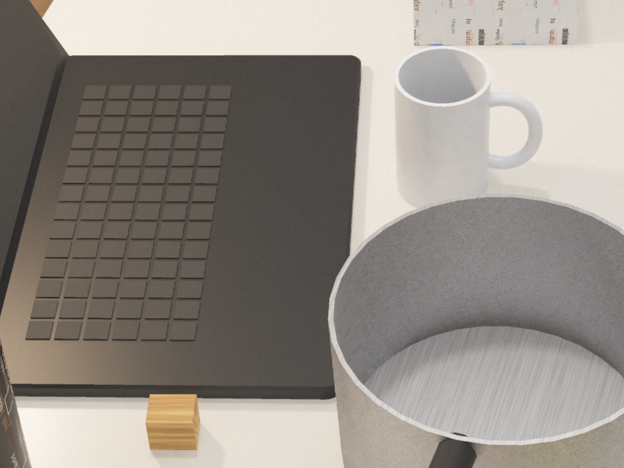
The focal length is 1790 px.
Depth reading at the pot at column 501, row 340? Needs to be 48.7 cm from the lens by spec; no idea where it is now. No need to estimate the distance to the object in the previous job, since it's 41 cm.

Estimated at 115.7 cm.

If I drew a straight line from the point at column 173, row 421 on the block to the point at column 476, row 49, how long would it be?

Approximately 44.7 cm.

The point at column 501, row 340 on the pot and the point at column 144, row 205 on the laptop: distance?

About 27.5 cm, straight-line.

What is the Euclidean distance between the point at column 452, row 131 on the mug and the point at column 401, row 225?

Around 14 cm.

